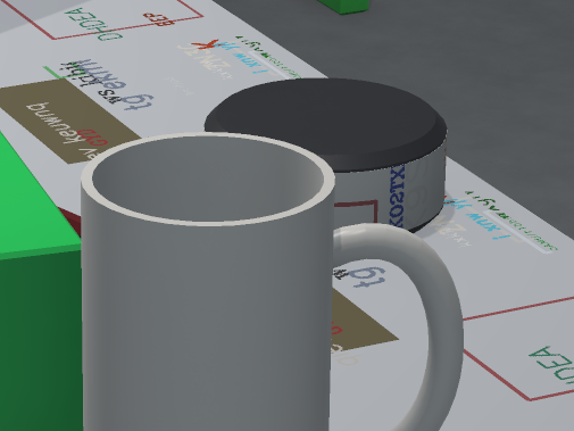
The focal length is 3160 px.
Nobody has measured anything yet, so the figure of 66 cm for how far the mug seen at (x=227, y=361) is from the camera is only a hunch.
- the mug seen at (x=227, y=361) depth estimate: 83.4 cm
